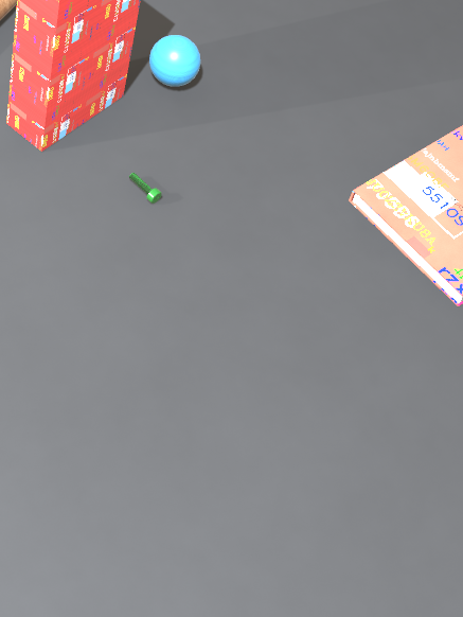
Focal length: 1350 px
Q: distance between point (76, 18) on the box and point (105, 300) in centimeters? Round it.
21 centimeters.
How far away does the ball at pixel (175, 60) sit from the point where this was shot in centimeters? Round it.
110 centimeters.
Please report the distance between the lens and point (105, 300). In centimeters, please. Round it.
99 centimeters.
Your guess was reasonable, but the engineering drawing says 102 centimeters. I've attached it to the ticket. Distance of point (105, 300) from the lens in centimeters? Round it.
102 centimeters.
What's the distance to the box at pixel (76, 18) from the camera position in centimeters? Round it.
100 centimeters.
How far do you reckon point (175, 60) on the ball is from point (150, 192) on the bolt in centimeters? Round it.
13 centimeters.
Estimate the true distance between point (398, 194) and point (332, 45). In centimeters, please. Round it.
19 centimeters.
